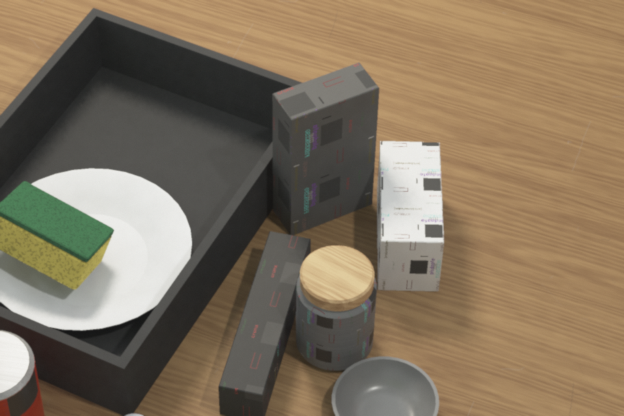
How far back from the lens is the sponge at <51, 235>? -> 1.55 m
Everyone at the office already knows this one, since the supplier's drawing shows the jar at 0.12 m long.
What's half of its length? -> 0.06 m
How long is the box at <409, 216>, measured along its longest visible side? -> 0.15 m
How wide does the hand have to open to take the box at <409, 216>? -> 0.06 m
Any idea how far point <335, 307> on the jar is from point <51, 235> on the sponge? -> 0.29 m
